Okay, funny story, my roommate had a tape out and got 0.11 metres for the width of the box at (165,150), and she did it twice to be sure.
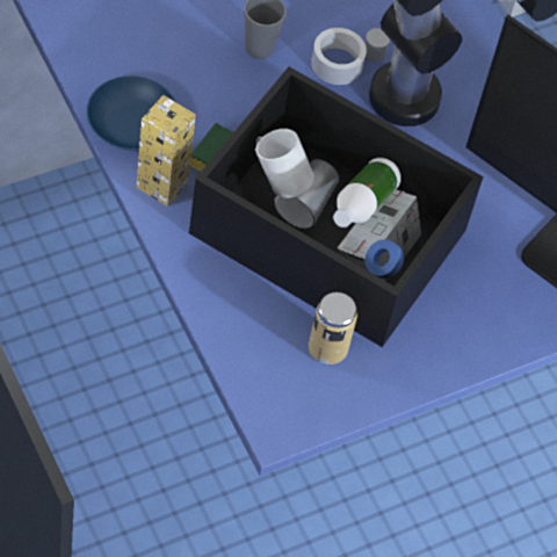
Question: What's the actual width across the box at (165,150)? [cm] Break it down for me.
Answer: Physical span = 11.0 cm (your figure)
There's nothing to calculate: the width is 11.0 cm.
